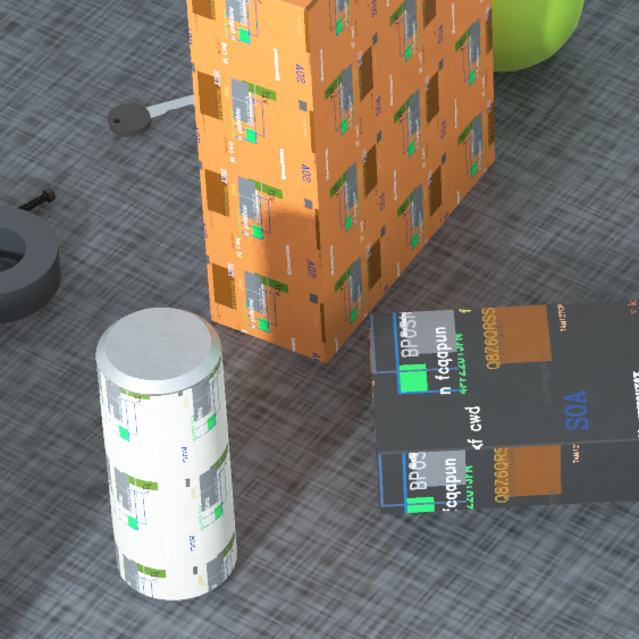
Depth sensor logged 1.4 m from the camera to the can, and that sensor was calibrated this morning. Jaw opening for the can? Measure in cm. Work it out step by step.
Depth = 140.0 cm (from the question)
Endpoints: (107, 460), (228, 448)
Size in the image = √((228 − 107)² + (460 − 448)²) = 122 px
Focal length ≈ 4490 px
Physical size = depth × size in the image ÷ focal length = 140.0 × 122 ÷ 4490 = 3.8 cm
